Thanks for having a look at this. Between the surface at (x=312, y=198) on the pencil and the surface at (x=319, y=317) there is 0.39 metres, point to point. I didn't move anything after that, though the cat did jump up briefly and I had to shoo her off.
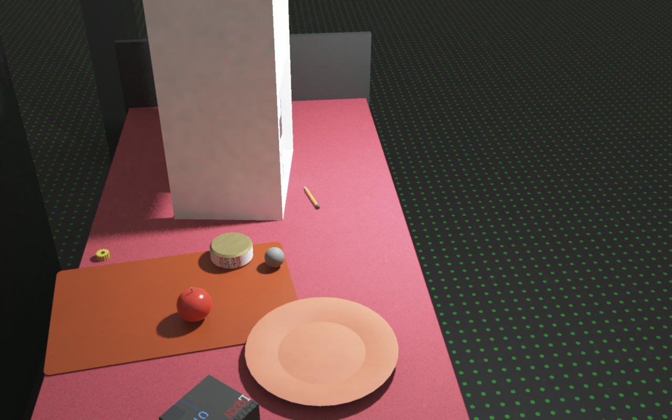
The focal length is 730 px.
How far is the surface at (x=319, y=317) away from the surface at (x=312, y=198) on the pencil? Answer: 0.39 metres
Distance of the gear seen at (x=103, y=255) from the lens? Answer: 1.41 metres
